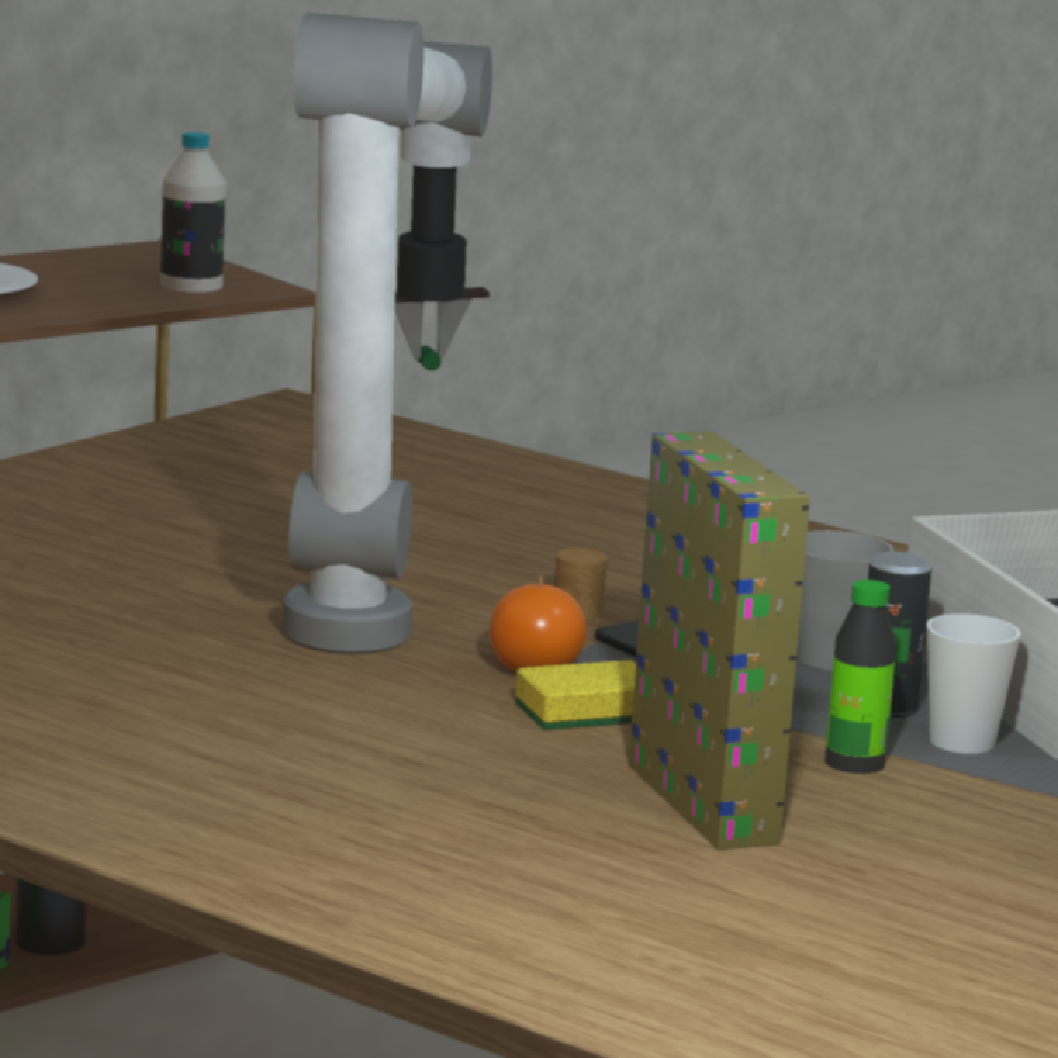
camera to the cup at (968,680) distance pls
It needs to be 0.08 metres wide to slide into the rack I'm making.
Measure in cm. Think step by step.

Actual span ~ 6.5 cm
Opposite edges: (929, 683), (1008, 683)
Span in the image = 1008 - 929 = 79 px
Focal length ~ 3330 px
Distance = focal length * actual span / span in the image = 3330 * 6.5 / 79 = 274.0 cm
